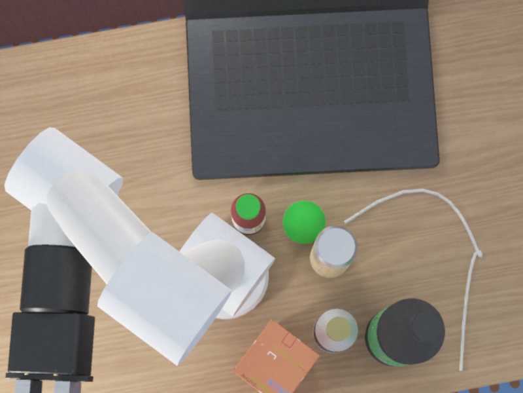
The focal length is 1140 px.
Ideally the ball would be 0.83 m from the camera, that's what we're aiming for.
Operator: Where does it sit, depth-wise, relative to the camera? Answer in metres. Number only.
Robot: 1.47
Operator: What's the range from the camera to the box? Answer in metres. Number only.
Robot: 1.3
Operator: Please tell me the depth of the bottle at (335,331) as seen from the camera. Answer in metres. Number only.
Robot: 1.39
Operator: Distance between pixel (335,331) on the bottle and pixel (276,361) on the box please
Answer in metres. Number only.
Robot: 0.12
